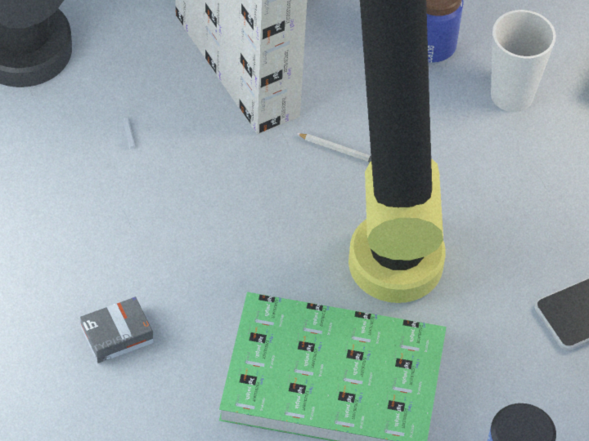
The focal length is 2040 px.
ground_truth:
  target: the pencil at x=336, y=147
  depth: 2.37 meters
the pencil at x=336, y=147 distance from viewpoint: 2.37 meters
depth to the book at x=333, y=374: 2.17 meters
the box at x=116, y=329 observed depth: 2.2 meters
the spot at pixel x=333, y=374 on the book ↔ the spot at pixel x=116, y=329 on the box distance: 0.24 meters
